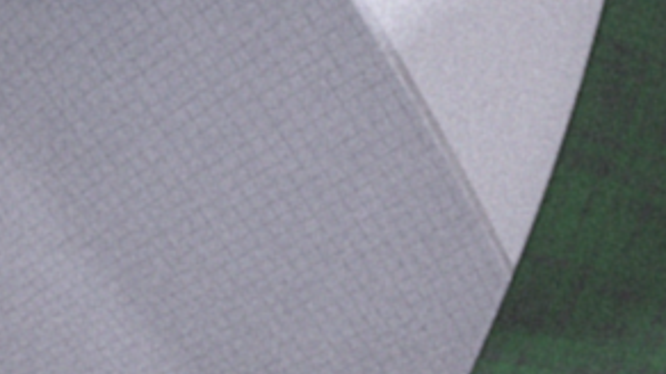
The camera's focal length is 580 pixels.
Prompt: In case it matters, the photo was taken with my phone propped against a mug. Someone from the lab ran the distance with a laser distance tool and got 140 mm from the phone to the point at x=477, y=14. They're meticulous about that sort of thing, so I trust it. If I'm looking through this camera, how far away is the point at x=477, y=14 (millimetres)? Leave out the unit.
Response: 140

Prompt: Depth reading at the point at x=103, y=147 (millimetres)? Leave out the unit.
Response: 878

